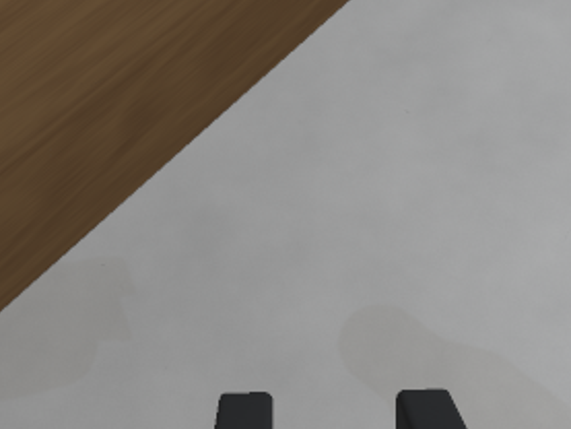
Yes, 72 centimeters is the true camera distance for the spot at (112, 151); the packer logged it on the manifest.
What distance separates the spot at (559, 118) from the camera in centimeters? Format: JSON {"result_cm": 33.3}
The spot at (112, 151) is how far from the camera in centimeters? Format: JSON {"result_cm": 72}
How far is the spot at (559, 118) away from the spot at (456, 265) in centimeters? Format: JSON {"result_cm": 8.8}
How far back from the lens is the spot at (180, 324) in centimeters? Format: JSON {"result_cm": 30.2}
